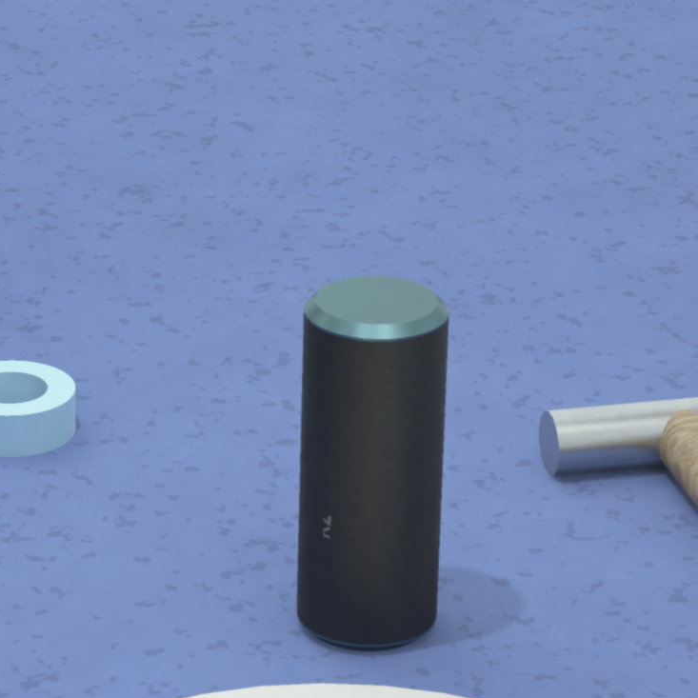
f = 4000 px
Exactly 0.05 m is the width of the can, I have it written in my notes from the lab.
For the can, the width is 0.05 m.
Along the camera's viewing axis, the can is 1.4 m out.
